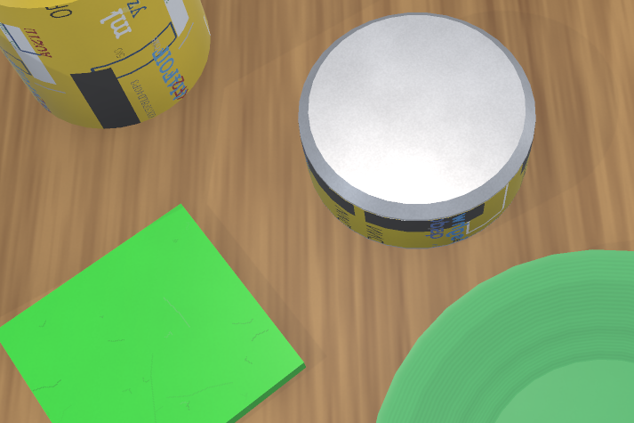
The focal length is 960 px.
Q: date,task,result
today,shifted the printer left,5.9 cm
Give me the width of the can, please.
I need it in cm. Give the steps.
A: Distance from the camera ≈ 33.8 cm
Opposite edges: (300, 130), (533, 130)
Size in the image = 533 - 300 = 233 px
True size = distance from the camera × size in the image / focal length = 33.8 × 233 / 960 = 8.2 cm
